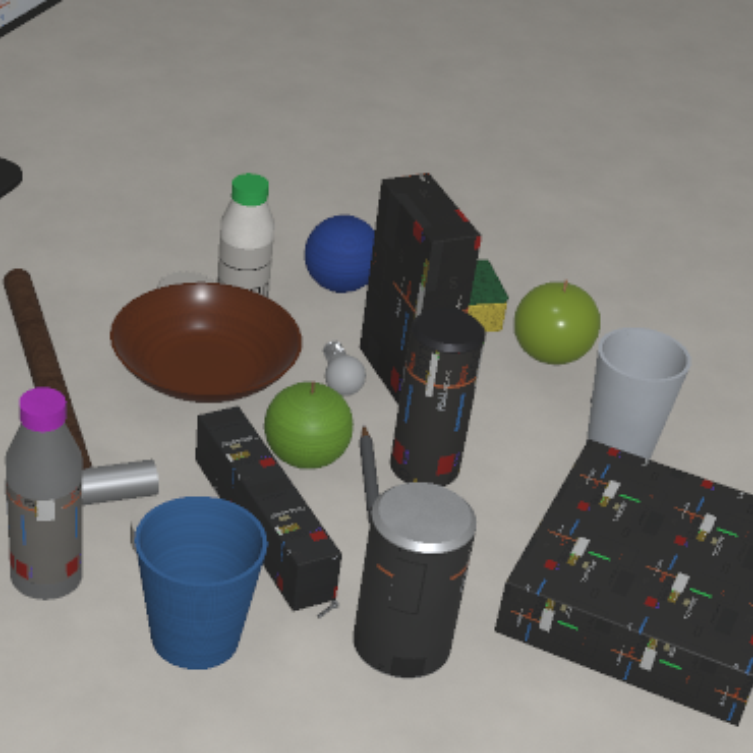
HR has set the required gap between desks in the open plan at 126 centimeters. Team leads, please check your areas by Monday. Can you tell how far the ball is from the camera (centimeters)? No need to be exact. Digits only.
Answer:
139
